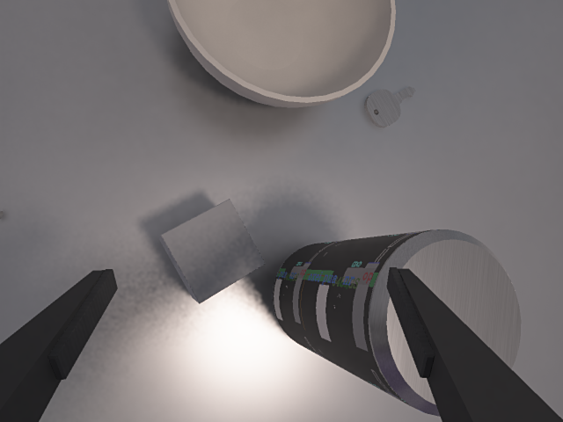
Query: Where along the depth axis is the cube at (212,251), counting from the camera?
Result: approximately 19.9cm
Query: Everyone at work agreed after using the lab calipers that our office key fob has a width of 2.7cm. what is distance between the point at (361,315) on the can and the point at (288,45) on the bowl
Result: approximately 19.6cm
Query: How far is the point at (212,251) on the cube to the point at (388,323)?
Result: approximately 9.9cm
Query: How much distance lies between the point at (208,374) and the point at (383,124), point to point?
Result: approximately 20.1cm
